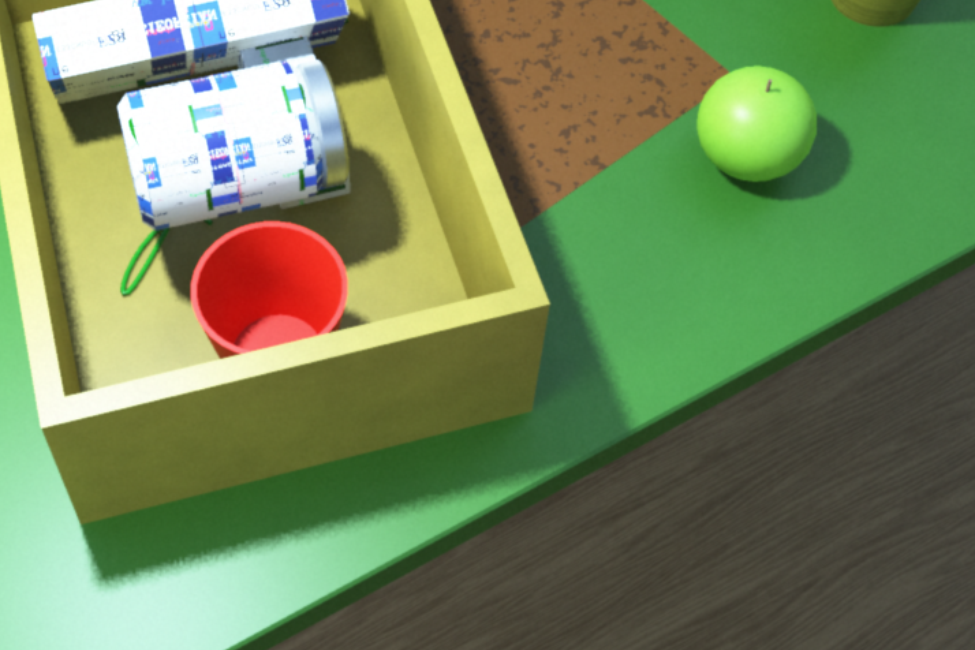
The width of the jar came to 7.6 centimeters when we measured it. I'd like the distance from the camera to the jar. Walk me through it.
Physical size = 7.6 cm (given)
Endpoints: (221, 74), (250, 209)
Apparent size = sqrt((250 - 221)^2 + (209 - 74)^2) = 138 px
Focal length: about 1570 px
Distance = focal length * physical size / apparent size = 1570 * 7.6 / 138 = 86.5 cm
